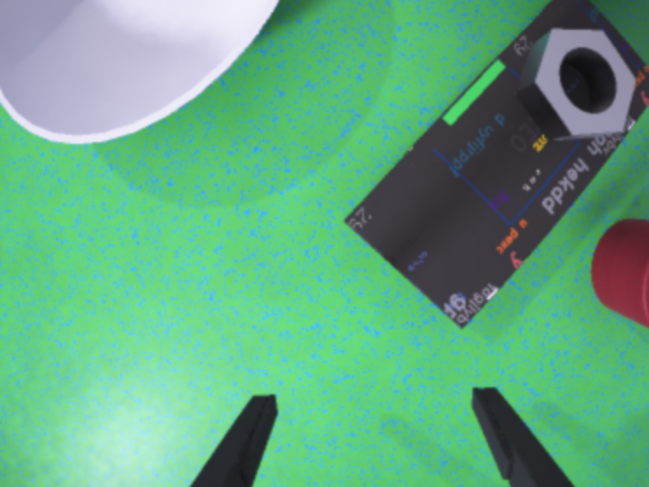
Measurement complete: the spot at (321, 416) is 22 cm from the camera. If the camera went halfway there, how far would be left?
11 cm.
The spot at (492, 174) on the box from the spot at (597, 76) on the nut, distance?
Approx. 6.9 cm.
